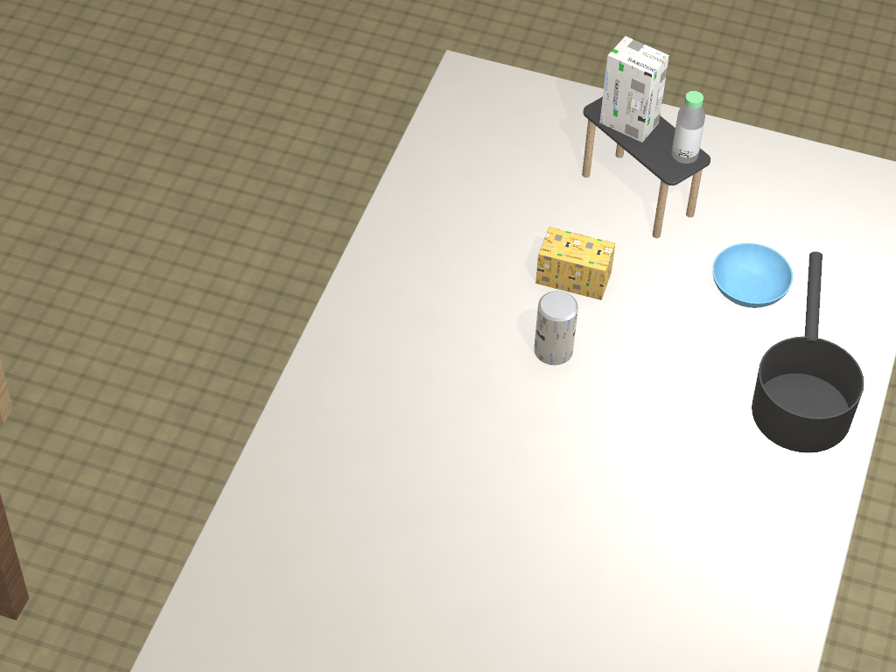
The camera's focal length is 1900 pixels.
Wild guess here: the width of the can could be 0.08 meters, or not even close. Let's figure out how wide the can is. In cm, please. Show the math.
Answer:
Distance ≈ 312.7 cm
Endpoints: (536, 325), (575, 330)
Span in the image = √((575 − 536)² + (330 − 325)²) = 39 px
Actual span = distance × span in the image ÷ focal length = 312.7 × 39 ÷ 1900 = 6.4 cm
